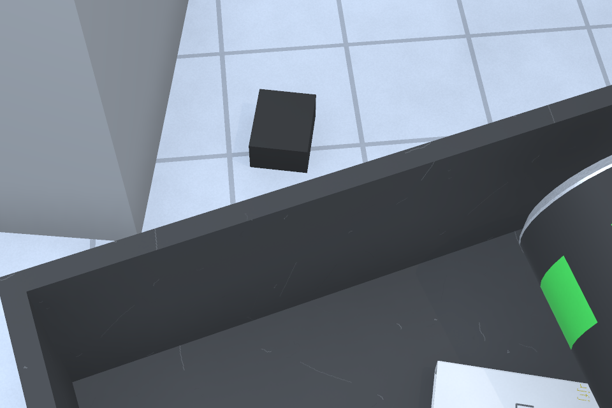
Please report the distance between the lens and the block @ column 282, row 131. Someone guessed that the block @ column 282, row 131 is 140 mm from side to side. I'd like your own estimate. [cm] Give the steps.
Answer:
Actual size ≈ 2.6 cm
Edges: (252, 127), (312, 134)
Size in the image = √((312 − 252)² + (134 − 127)²) = 60 px
Focal length ≈ 970 px
Distance = focal length × actual size / size in the image = 970 × 2.6 / 60 = 42.0 cm
